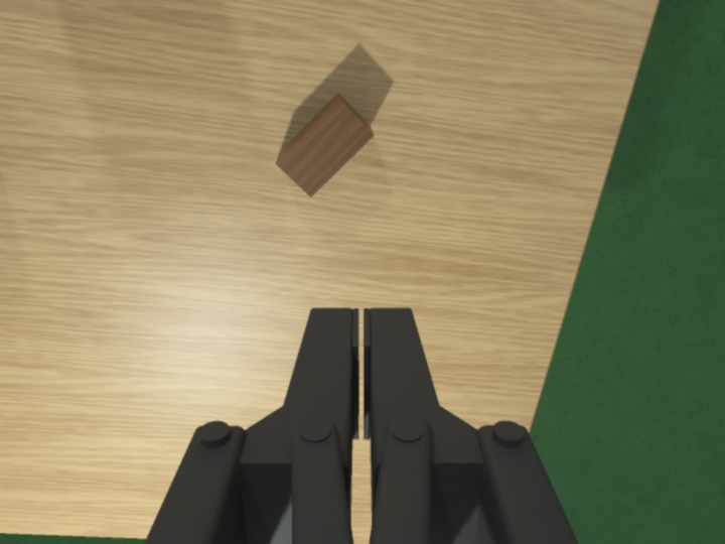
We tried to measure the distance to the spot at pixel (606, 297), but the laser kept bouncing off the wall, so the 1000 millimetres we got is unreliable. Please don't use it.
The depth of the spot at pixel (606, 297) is 1243 millimetres.
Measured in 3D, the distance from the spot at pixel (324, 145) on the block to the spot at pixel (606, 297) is 1093 millimetres.
